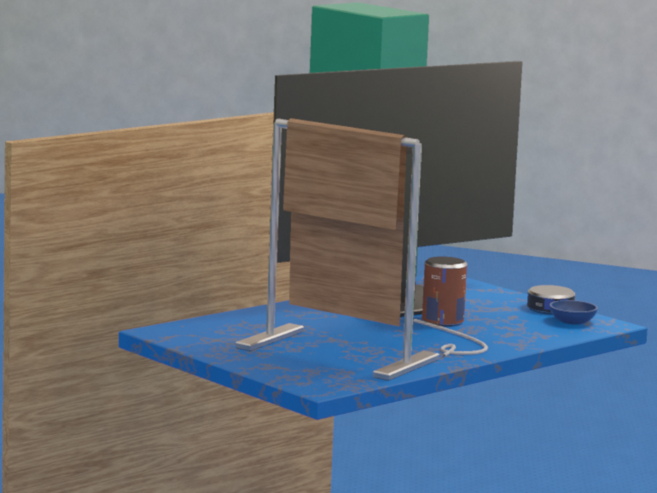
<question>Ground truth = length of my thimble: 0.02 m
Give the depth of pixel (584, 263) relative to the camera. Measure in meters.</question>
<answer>7.54 m</answer>
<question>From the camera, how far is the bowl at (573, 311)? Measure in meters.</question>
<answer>3.96 m</answer>
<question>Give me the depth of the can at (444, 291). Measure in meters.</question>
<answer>3.92 m</answer>
